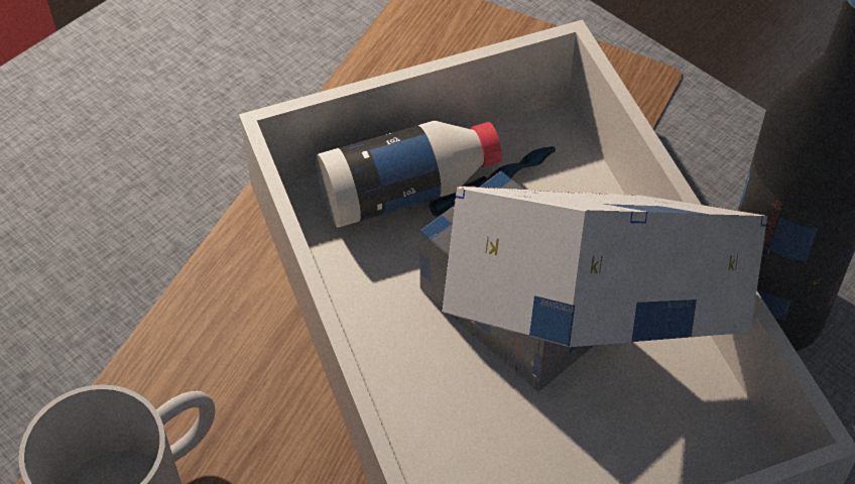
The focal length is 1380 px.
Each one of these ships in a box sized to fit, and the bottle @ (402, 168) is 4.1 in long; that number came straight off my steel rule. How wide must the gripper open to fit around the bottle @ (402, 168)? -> approx. 1.6 in
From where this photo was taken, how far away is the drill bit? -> approx. 31.8 in
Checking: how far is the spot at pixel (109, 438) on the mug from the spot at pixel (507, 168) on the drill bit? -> approx. 10.9 in
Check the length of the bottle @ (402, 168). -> 4.1 in
